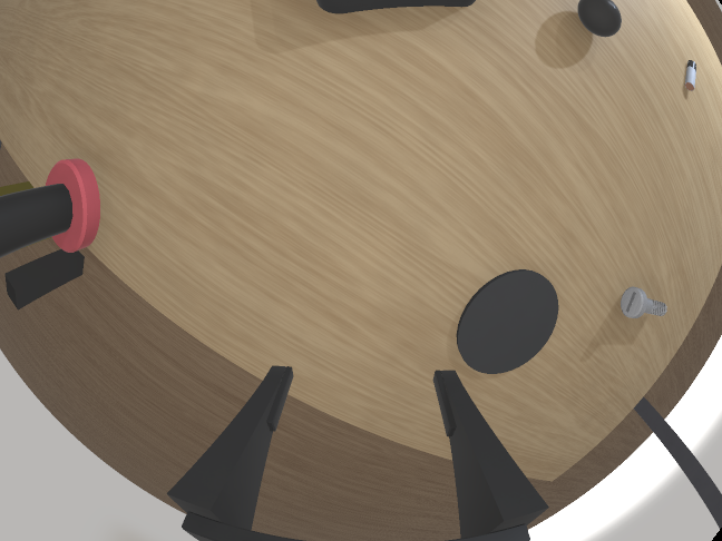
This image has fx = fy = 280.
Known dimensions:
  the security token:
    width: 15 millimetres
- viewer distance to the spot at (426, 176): 170 millimetres.
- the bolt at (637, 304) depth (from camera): 177 millimetres.
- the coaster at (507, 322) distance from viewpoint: 201 millimetres.
